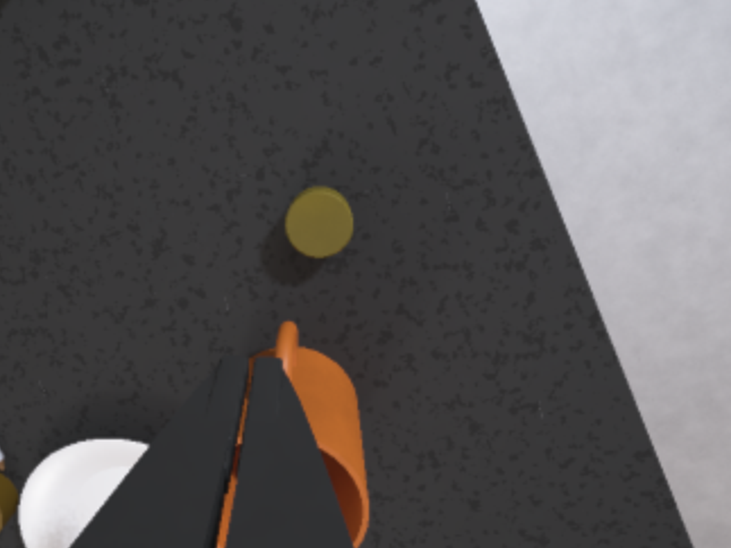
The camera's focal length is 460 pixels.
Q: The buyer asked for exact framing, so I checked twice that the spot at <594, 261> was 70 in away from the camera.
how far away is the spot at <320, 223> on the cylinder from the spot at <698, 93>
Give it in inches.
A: I get 68.2 in.
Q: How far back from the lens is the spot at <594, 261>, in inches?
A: Depth: 70 in.
